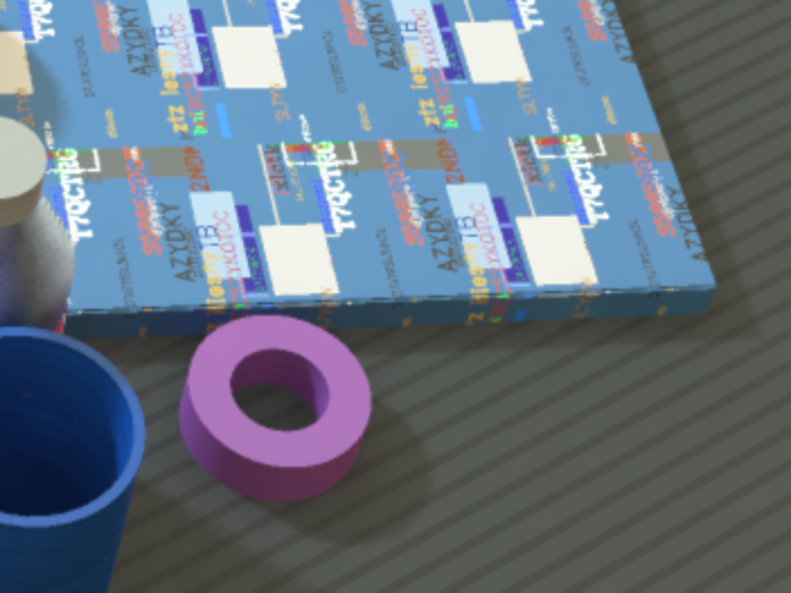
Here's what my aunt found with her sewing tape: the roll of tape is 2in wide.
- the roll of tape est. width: 2in
